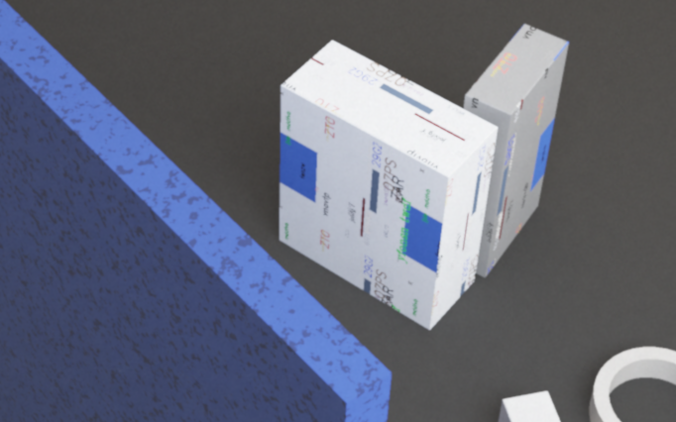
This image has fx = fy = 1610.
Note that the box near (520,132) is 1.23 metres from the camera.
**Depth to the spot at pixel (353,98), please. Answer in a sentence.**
The scene depth at the spot at pixel (353,98) is 1.2 metres.

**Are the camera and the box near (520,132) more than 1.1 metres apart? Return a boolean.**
true

